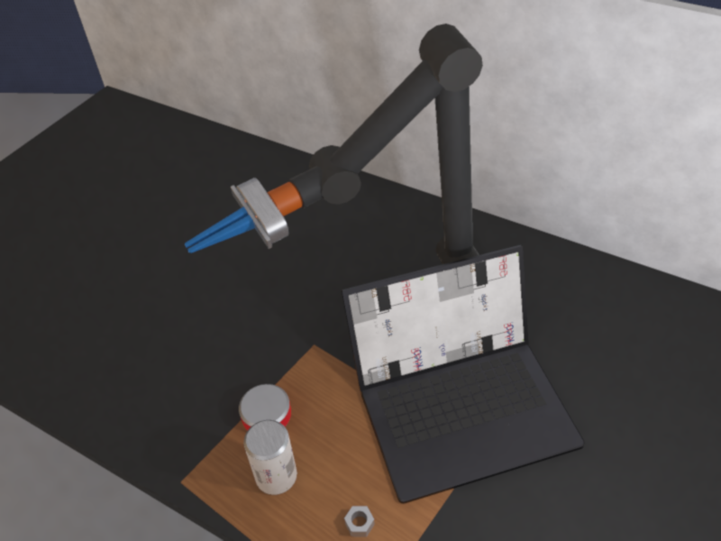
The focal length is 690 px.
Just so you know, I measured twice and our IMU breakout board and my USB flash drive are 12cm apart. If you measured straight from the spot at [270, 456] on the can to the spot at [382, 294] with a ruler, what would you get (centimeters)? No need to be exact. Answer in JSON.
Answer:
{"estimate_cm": 31}
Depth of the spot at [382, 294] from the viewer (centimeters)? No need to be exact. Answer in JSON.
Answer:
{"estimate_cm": 114}
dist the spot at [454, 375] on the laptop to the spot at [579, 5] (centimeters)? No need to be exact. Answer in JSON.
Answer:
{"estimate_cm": 64}
